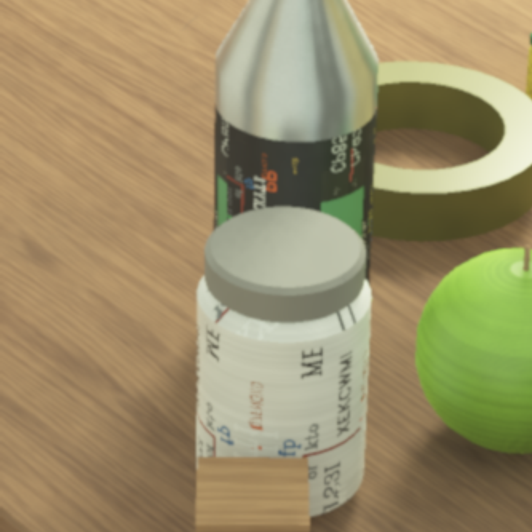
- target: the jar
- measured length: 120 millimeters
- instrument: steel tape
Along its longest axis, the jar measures 120 millimeters.
